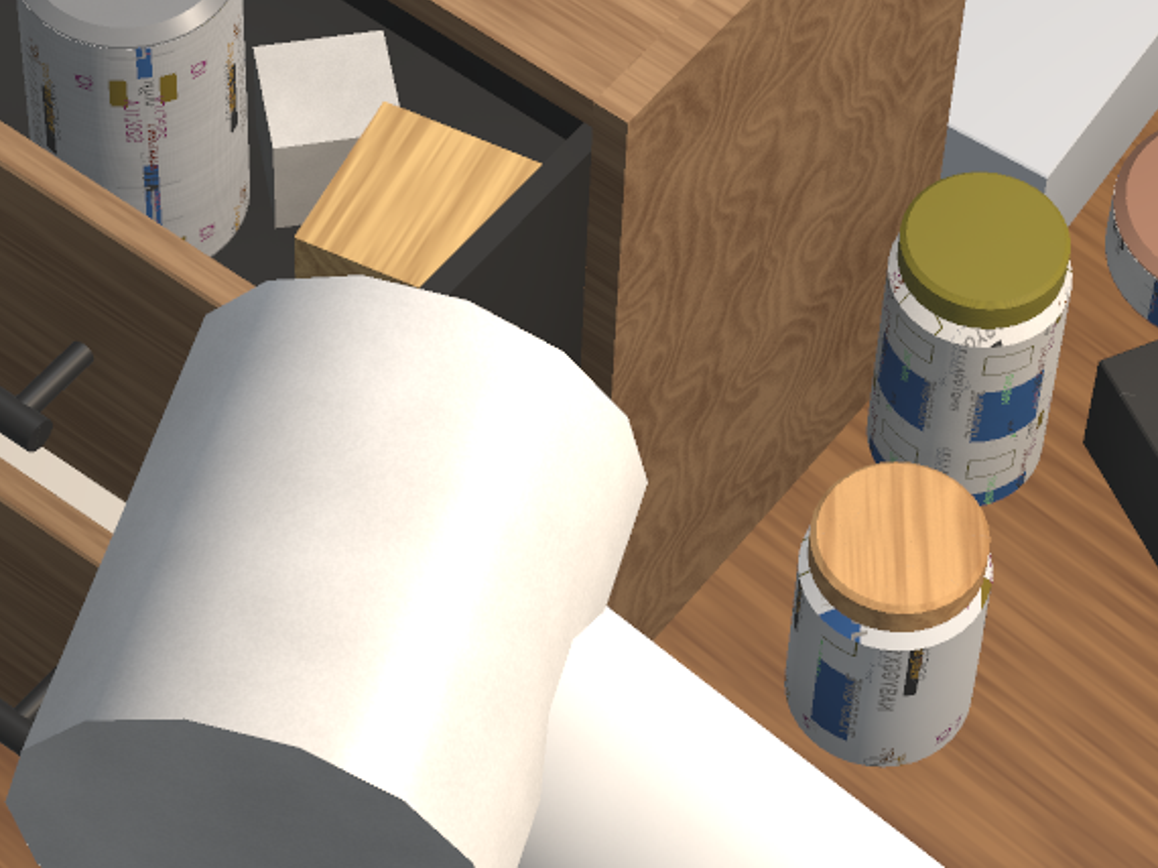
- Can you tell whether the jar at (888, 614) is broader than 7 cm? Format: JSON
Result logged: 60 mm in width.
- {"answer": false}
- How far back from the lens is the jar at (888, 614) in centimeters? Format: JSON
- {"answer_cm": 152}
